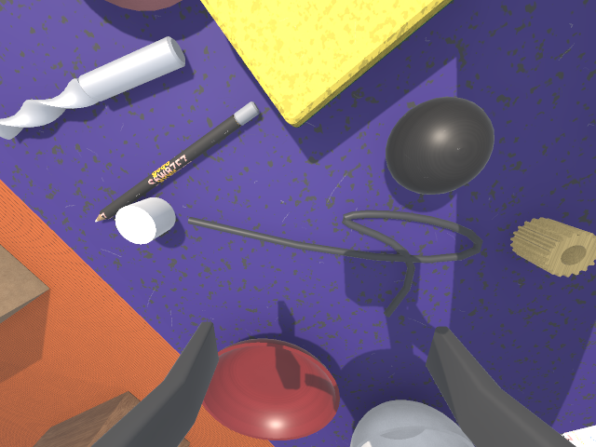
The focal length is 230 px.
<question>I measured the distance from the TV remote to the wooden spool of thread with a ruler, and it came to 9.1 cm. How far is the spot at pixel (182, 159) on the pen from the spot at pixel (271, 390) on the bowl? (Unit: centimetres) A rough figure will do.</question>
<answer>20</answer>
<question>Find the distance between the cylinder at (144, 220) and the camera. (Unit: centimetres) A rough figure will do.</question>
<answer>13</answer>
